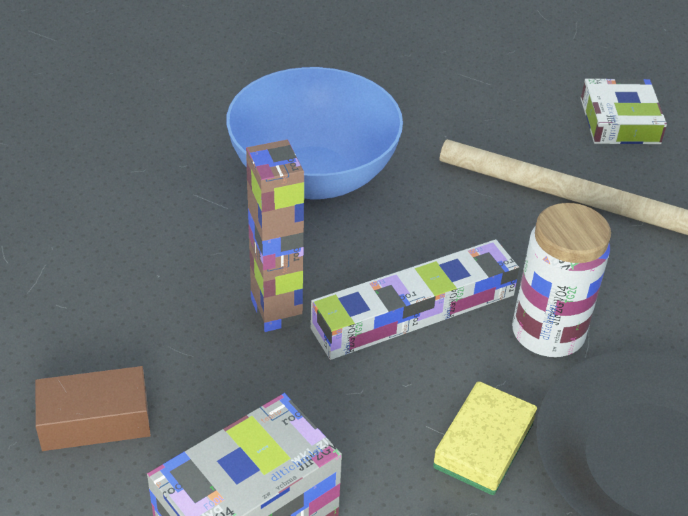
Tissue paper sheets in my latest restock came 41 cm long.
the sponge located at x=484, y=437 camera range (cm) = 96
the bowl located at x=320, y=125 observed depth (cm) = 127
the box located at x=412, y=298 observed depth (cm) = 105
